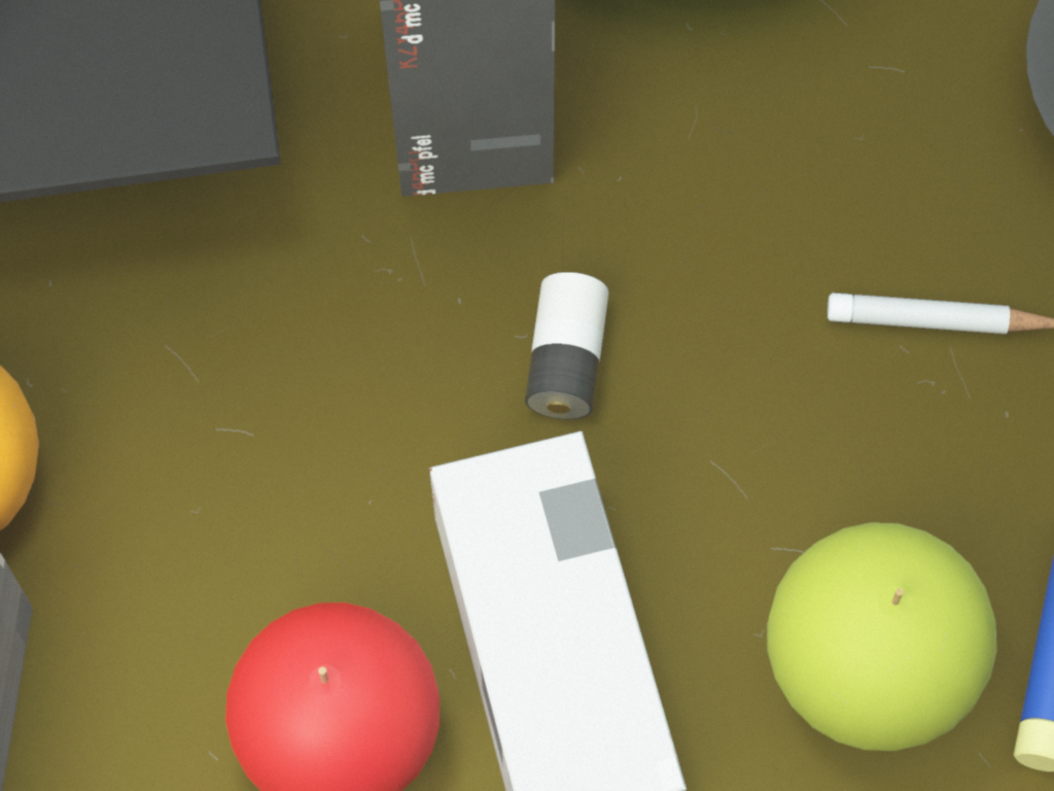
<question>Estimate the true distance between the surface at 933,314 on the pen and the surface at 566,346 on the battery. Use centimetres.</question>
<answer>14.3 cm</answer>
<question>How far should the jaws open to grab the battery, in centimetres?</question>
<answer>2.5 cm</answer>
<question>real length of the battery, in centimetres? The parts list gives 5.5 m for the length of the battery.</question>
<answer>About 5.5 cm, going by the photo. Is 5.5 m a typo?</answer>
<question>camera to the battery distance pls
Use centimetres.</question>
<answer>88.1 cm</answer>
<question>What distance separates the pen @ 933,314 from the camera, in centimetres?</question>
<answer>90.3 cm</answer>
